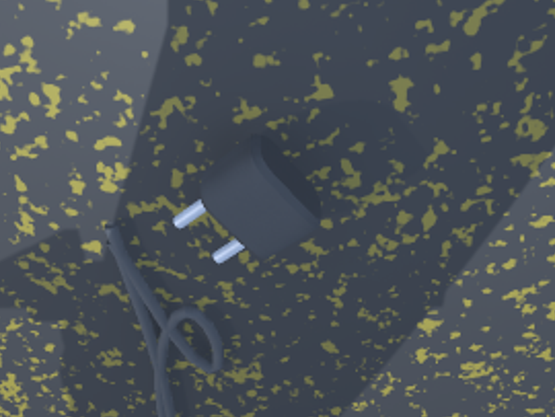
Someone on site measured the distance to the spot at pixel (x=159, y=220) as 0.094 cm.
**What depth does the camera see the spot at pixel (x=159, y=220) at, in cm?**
0.094 cm can't be right. It looks like about 20.1 cm.

